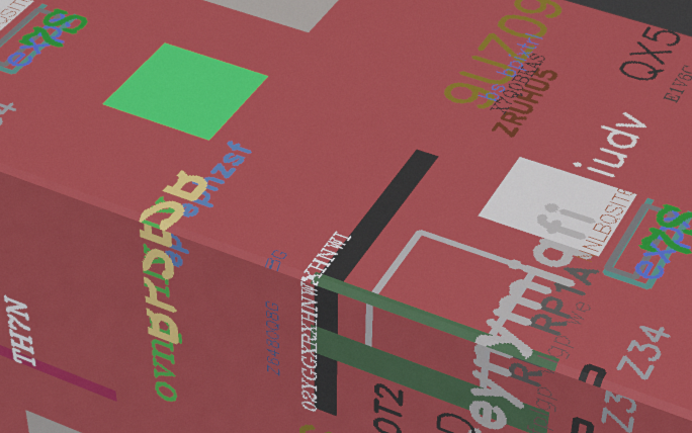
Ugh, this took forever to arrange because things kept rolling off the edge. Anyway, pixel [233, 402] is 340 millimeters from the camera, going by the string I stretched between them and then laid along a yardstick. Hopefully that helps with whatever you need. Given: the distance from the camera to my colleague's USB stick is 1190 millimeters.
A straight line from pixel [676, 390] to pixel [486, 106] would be 78 millimeters long.
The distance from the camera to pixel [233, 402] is 340 millimeters.
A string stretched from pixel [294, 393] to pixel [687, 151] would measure 85 millimeters.
